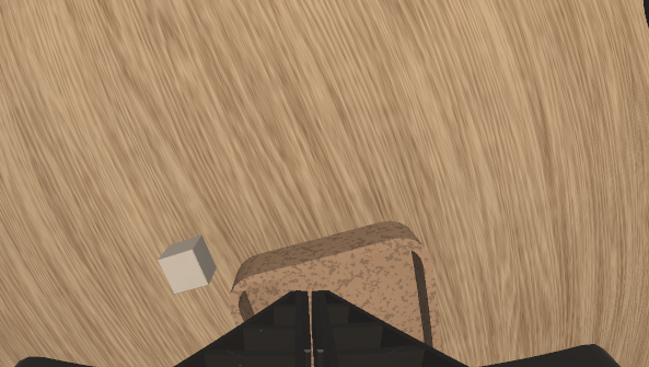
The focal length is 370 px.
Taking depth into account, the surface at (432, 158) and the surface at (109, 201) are 9 in apart.
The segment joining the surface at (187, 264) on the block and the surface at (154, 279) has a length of 2 in.
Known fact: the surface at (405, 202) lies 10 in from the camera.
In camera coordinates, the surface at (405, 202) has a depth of 10 in.
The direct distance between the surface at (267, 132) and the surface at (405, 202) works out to 4 in.
